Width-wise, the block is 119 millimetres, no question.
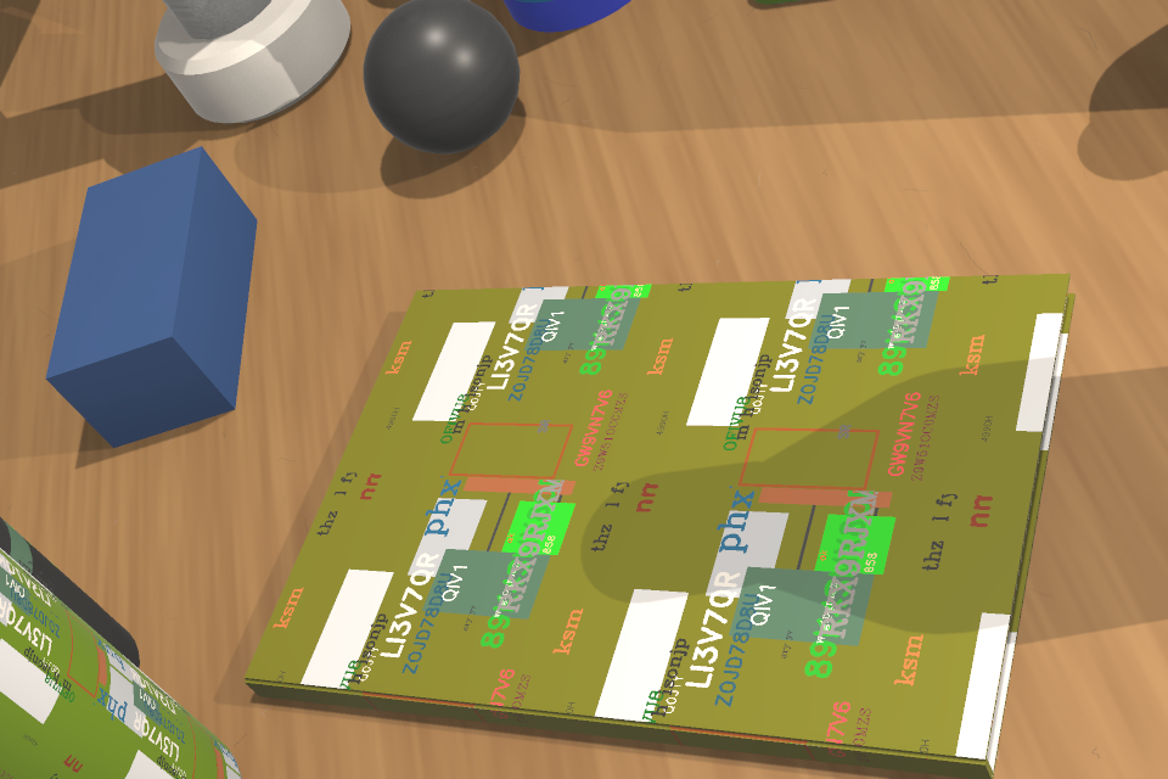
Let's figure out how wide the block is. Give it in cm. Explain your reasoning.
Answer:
Real size = 11.9 cm (your figure)
Answer: 11.9 cm
